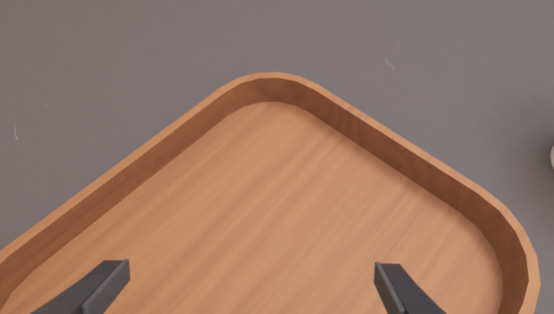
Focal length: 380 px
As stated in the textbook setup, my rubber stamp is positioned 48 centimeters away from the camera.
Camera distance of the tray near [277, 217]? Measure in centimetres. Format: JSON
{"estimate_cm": 20}
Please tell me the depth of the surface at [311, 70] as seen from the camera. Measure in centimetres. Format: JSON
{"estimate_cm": 27}
